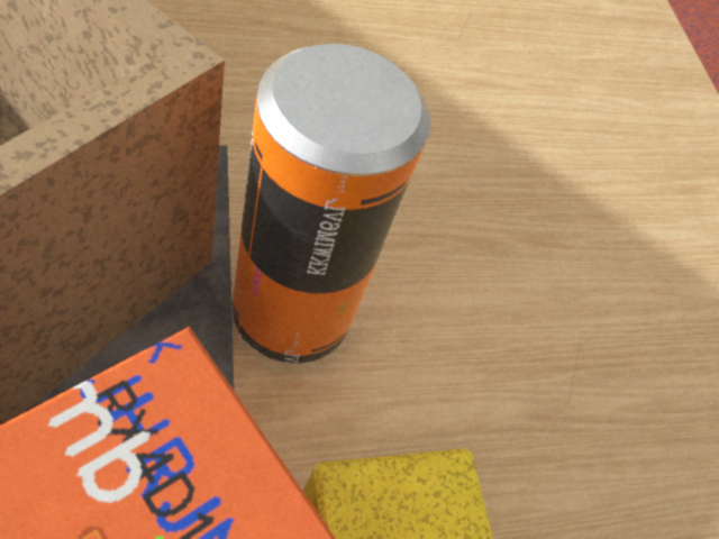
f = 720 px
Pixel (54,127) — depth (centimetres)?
20.4 cm
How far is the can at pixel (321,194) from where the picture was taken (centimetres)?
21.3 cm
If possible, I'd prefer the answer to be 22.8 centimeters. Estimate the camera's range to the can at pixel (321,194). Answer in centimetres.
21.3 cm
